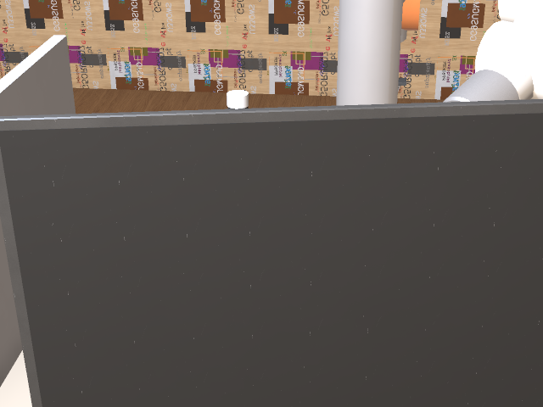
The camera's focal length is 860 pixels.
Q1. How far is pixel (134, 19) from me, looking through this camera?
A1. About 153 inches

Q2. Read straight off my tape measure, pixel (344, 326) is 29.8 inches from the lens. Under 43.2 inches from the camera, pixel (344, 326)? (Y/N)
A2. Y

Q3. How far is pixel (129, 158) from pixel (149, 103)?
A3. About 127.6 inches

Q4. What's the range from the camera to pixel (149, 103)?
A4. About 152 inches

